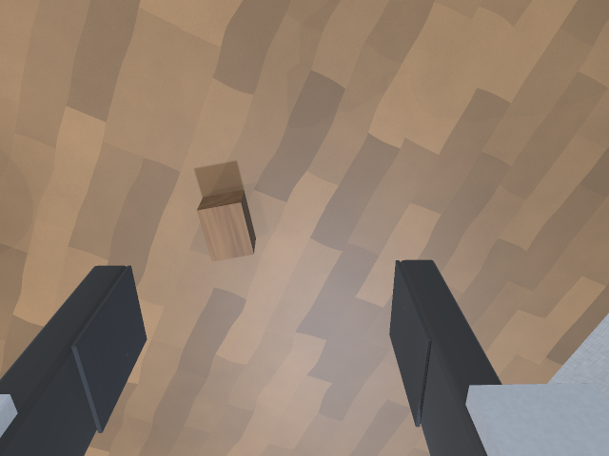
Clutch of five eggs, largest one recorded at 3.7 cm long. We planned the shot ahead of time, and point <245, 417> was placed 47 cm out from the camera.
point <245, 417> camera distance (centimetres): 47
